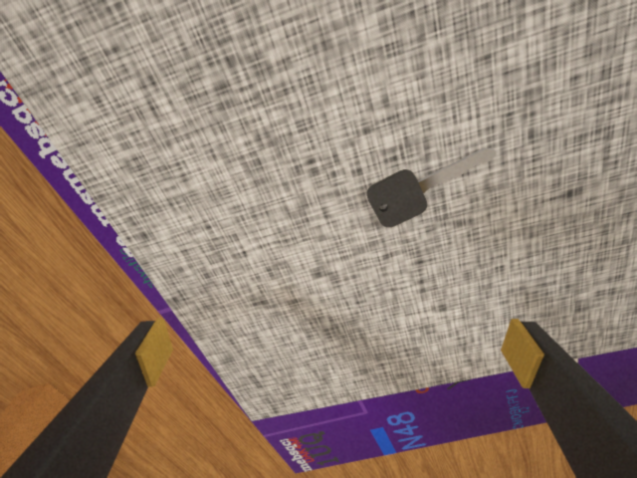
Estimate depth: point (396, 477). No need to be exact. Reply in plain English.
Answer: 149 cm from the camera.
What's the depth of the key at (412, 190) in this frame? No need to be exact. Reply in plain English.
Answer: It's roughly 14 cm from the lens.
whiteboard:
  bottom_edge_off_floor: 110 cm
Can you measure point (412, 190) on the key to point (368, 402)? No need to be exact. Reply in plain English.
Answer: I'd say 15 cm.
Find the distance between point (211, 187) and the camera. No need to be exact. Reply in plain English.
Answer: Somewhere near 15 cm.
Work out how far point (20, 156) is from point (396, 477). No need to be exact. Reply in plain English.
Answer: Approximately 174 cm.
